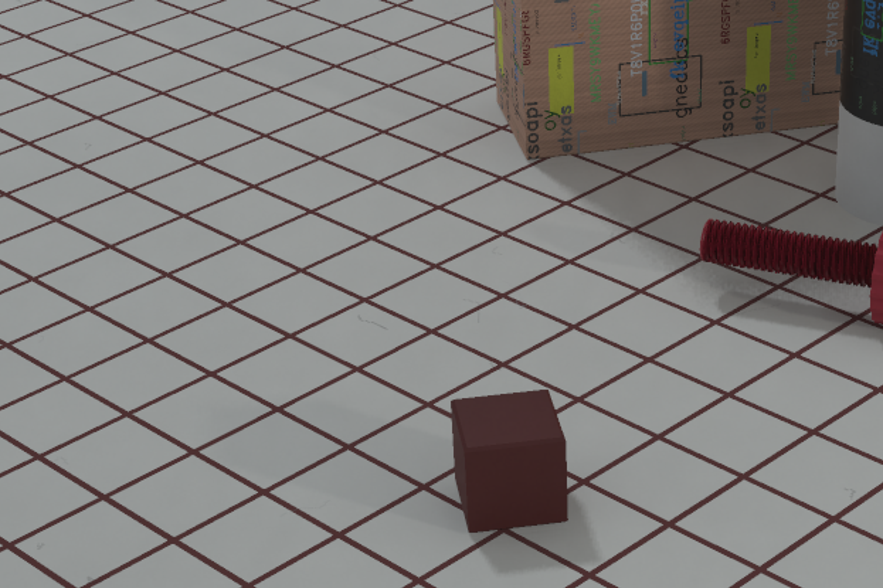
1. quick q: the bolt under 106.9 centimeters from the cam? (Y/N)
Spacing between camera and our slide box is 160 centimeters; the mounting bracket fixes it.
Y
